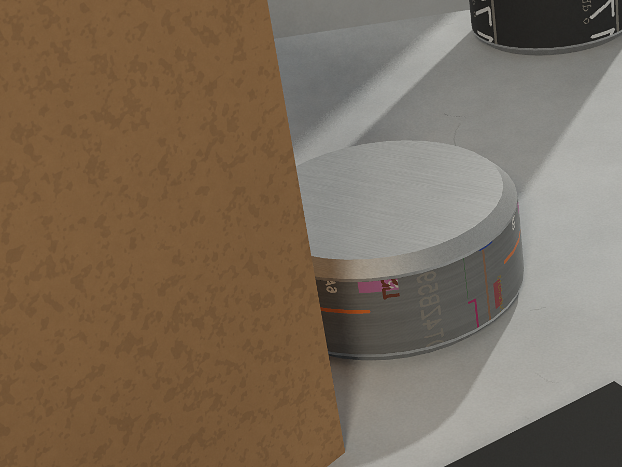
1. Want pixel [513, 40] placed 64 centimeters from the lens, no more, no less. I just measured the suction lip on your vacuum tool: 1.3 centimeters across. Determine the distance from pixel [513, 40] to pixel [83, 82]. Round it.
They're about 34 centimeters apart.
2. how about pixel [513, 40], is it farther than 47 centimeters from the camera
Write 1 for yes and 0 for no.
1
